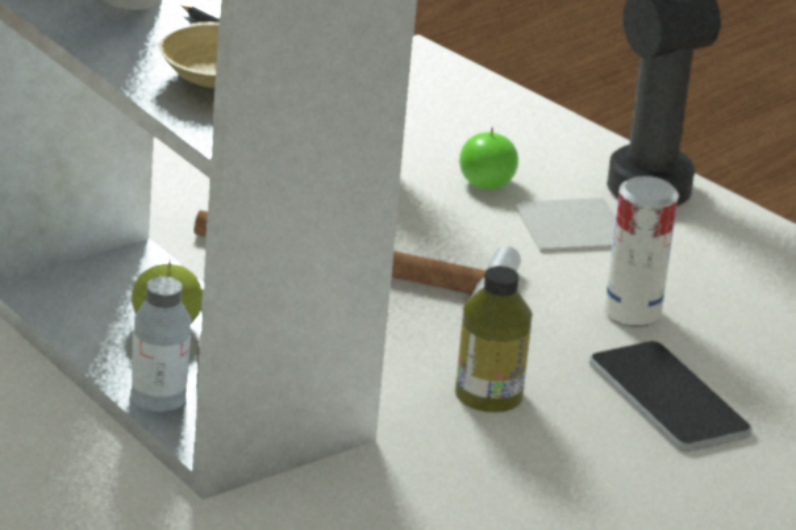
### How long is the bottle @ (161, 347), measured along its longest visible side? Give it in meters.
0.12 m

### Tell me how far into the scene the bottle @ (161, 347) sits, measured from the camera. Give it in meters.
2.56 m

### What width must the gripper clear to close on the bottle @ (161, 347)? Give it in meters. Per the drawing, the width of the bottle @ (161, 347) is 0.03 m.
0.03 m

